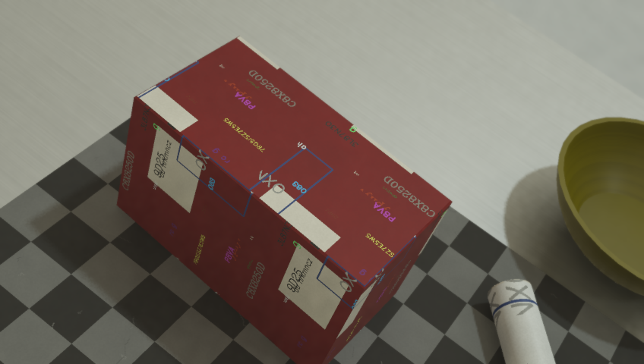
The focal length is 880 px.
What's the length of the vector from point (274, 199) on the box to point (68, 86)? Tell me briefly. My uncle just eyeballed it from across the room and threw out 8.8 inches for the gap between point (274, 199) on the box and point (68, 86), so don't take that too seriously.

6.3 inches

